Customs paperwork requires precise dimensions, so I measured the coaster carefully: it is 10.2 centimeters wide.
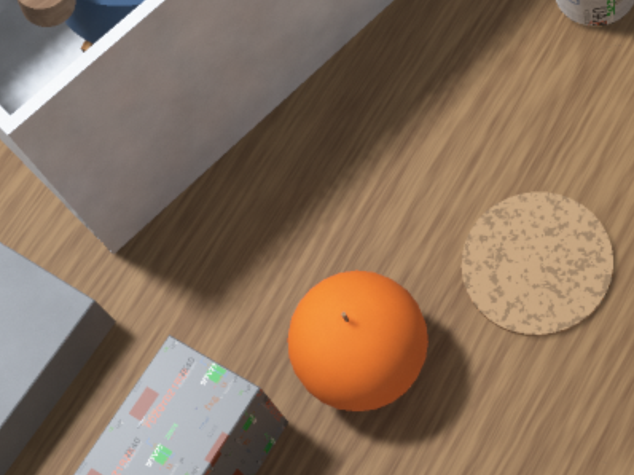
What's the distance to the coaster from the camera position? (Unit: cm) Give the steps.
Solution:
True size = 10.2 cm (given)
Edges: (462, 263), (612, 263)
Size in pixels = 612 - 462 = 150 px
Focal length: about 1460 px
Depth = focal length * true size / size in pixels = 1460 * 10.2 / 150 = 99.3 cm
